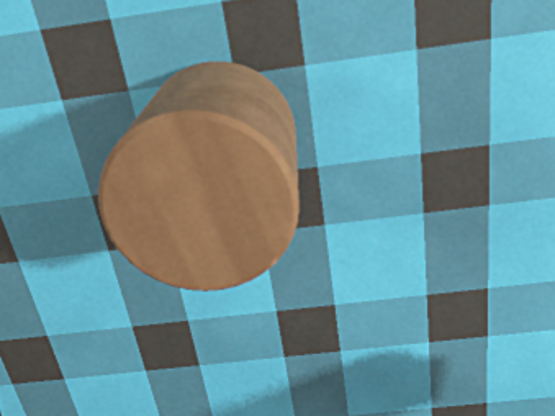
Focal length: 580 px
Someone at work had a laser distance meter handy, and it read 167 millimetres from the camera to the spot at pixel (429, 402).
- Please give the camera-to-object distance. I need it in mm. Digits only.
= 167
